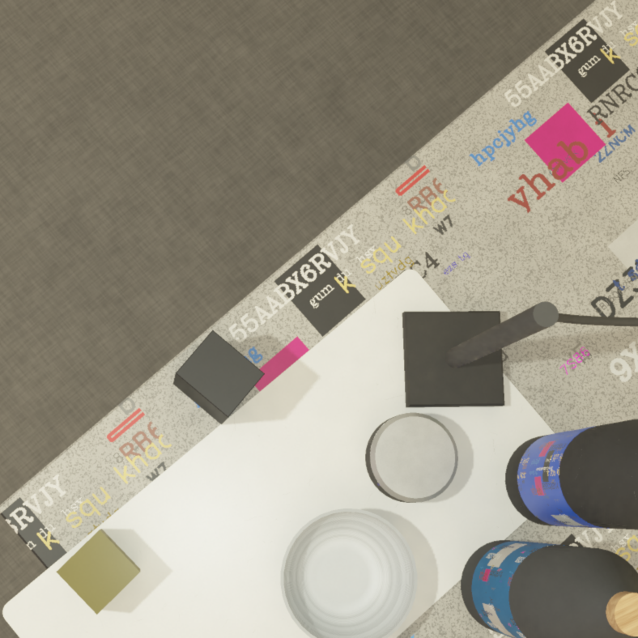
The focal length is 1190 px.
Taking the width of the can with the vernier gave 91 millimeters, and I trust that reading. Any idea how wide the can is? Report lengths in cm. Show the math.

True size ≈ 9.1 cm (your figure)
Answer: 9.1 cm
